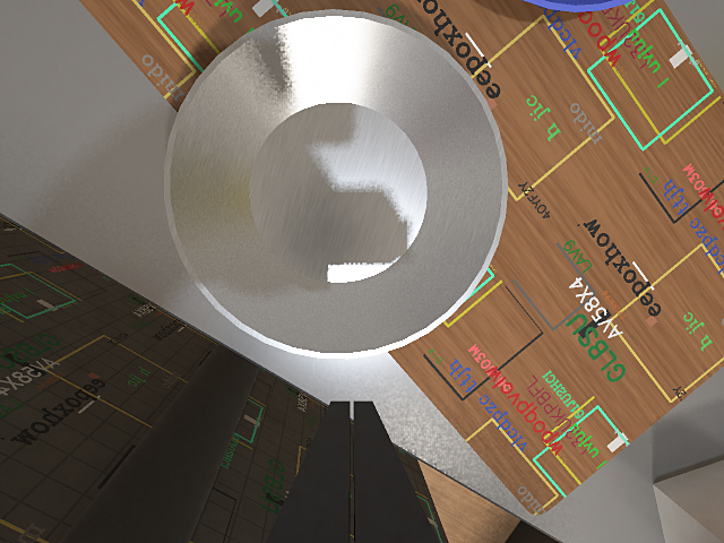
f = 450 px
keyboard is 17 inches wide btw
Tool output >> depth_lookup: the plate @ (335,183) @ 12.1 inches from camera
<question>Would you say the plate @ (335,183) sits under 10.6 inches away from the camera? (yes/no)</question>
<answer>no</answer>
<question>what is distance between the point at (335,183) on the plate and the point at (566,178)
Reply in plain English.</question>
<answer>The Euclidean distance from the point at (335,183) on the plate to the point at (566,178) measures 6.6 inches.</answer>
